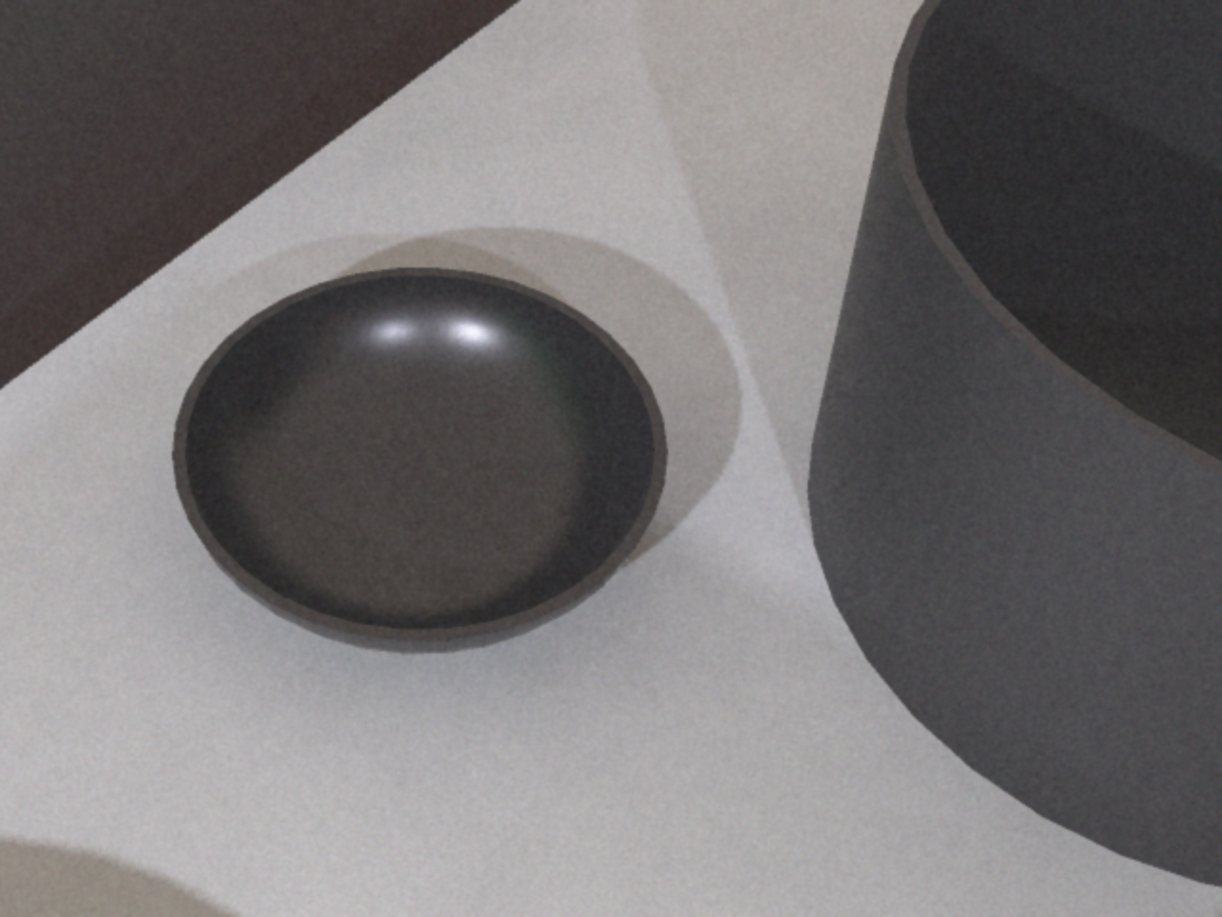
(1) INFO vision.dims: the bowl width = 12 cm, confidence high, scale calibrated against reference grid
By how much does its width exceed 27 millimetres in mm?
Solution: 93 millimetres
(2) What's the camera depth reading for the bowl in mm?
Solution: 463 millimetres
